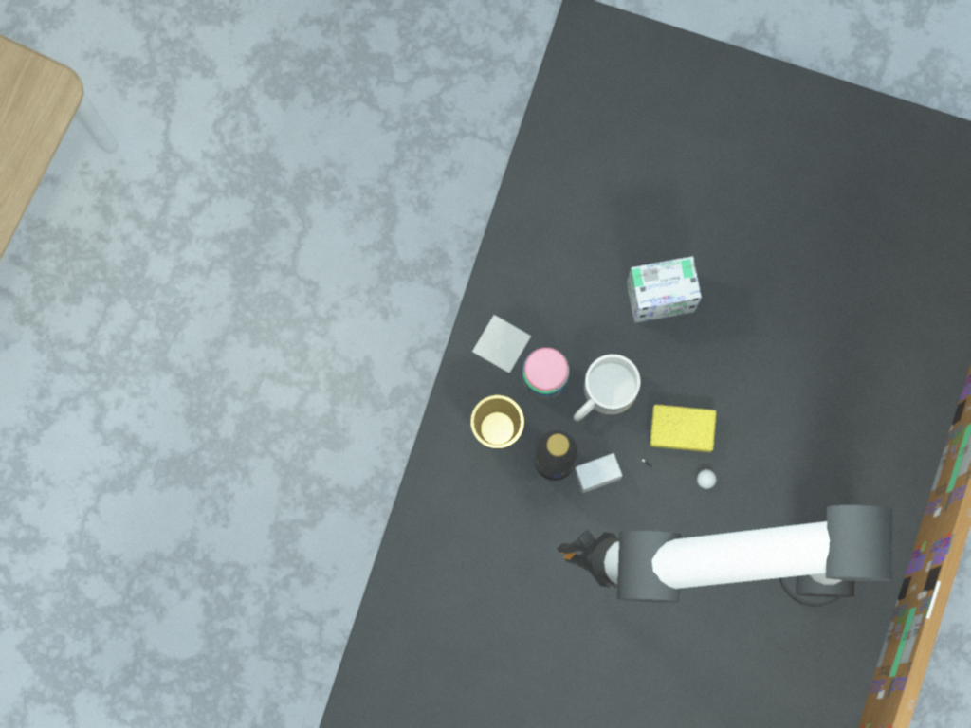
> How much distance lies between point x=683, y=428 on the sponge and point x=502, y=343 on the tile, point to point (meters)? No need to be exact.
Approximately 0.3 metres.
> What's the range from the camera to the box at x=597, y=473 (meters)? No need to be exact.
Approximately 4 metres.
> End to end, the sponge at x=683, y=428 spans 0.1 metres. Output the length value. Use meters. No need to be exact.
0.1 metres.
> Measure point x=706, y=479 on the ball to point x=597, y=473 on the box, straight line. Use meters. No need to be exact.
Approximately 0.2 metres.
